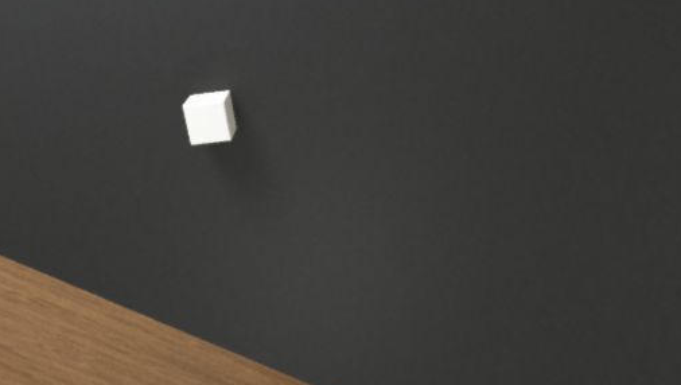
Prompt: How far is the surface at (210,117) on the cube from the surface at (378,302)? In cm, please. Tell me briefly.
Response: Around 21.2 cm, point to point.

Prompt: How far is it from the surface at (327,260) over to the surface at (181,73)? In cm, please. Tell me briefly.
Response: Around 18.8 cm.

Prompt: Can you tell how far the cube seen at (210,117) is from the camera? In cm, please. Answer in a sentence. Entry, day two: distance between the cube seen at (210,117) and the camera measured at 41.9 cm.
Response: The depth is 41.9 cm.

